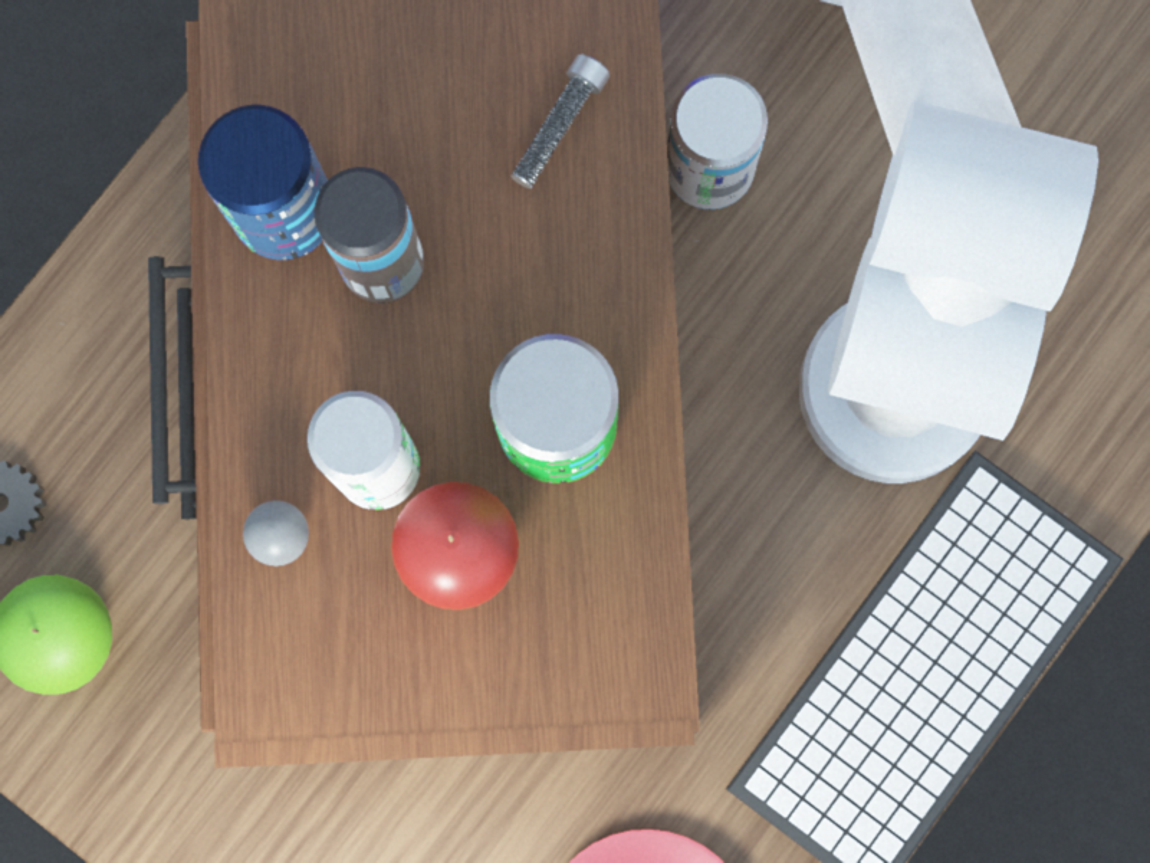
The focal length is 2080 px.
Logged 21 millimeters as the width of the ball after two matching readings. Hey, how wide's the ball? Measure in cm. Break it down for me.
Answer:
True span: about 2.1 cm (as stated)
So the width is 2.1 cm.
